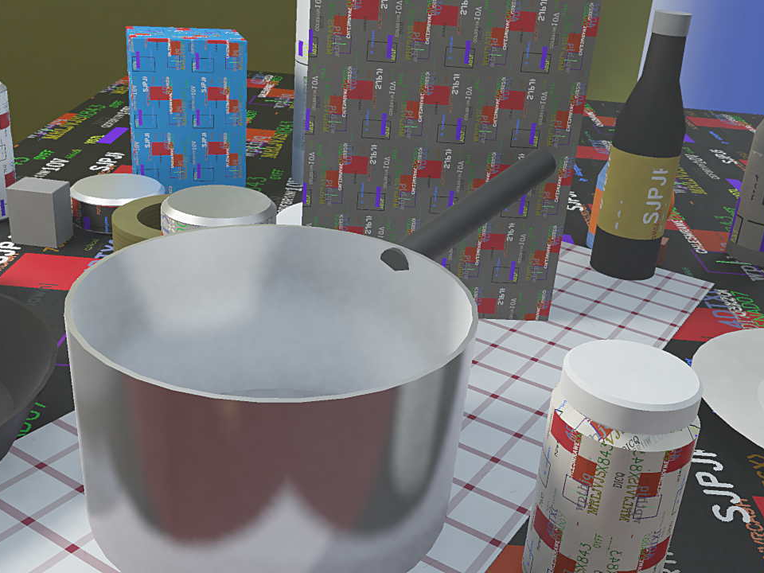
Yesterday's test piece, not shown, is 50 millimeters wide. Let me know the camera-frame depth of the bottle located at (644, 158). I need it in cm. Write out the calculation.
True size ≈ 5.8 cm
Edges: (613, 137), (680, 151)
Apparent size = √((680 − 613)² + (151 − 137)²) = 68 px
Focal length ≈ 870 px
Distance from the camera = focal length × true size / apparent size = 870 × 5.8 / 68 = 74.2 cm
